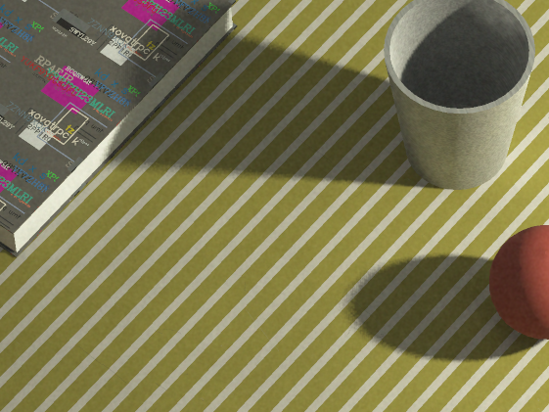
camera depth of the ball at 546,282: 2.05 m
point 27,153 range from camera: 2.13 m
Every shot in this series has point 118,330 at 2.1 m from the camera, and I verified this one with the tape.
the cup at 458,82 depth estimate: 2.15 m
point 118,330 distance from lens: 2.1 m
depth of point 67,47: 2.16 m
